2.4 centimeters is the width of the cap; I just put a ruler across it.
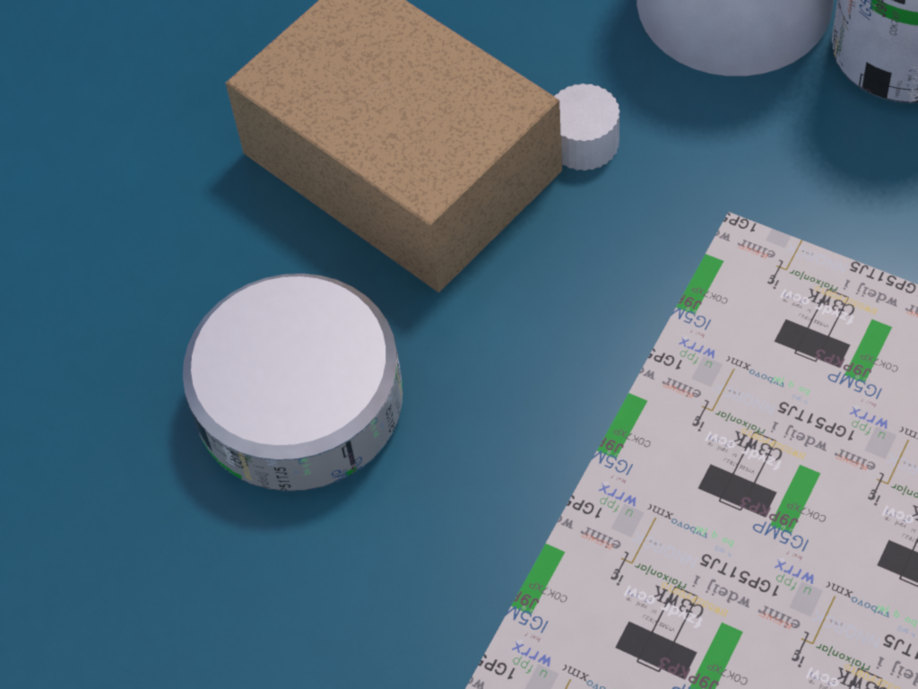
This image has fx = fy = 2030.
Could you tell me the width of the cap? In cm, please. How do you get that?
Actual span = 2.4 cm (as stated)
So the width is 2.4 cm.
